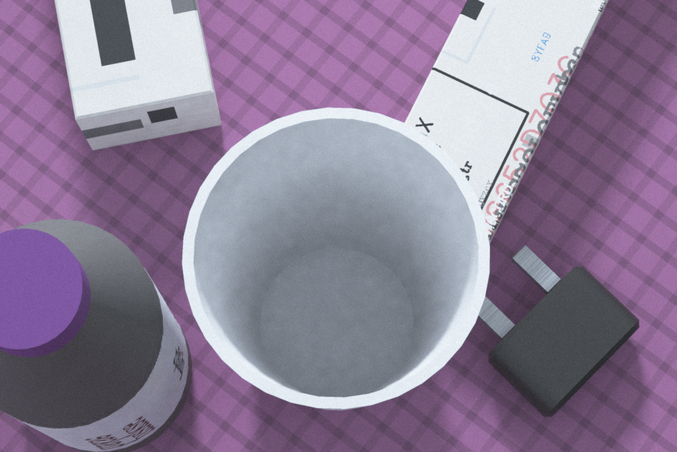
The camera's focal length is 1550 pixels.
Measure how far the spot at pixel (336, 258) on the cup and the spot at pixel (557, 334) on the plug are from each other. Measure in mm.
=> 79 mm
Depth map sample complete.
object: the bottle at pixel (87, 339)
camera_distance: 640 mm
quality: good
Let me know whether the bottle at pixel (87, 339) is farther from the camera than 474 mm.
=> yes
